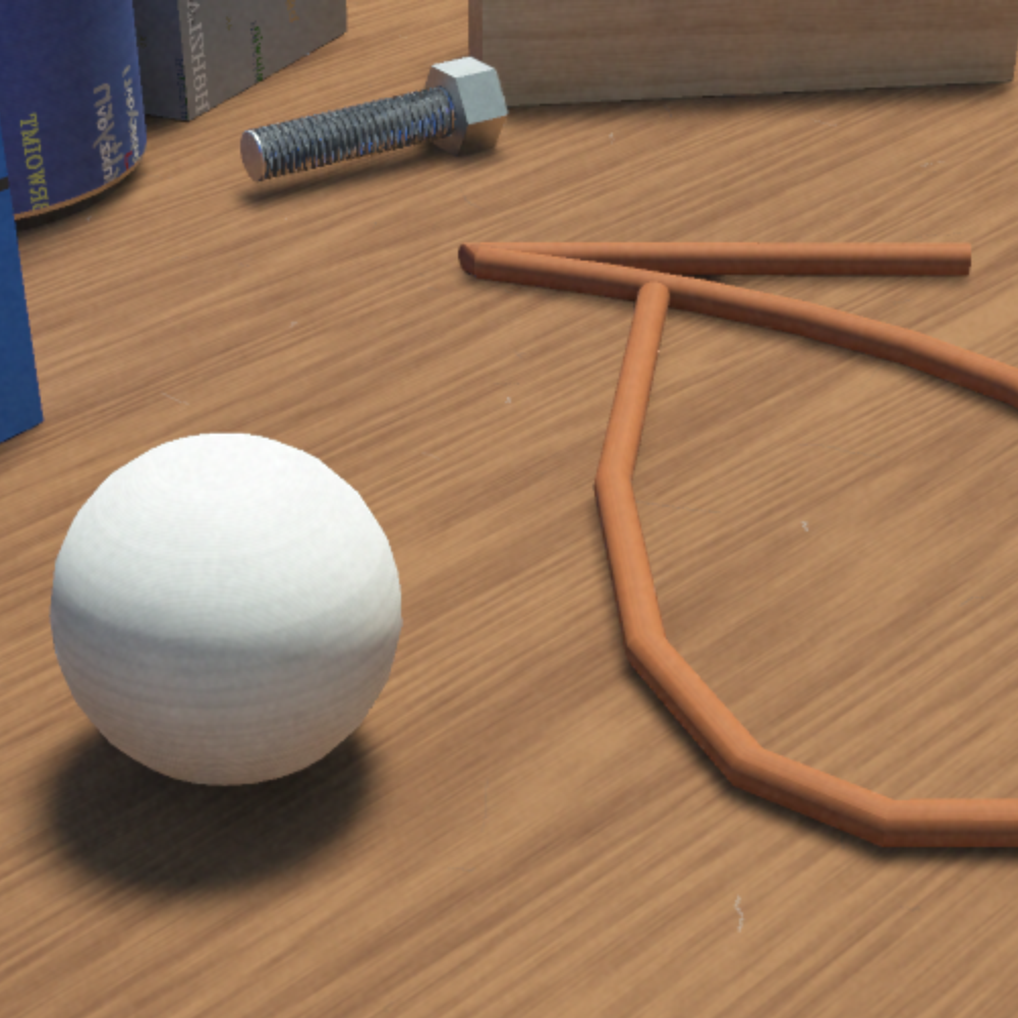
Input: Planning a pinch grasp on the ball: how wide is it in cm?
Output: 3.8 cm.
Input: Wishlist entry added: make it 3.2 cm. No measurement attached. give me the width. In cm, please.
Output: 3.8 cm.
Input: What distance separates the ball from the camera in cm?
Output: 21.4 cm.
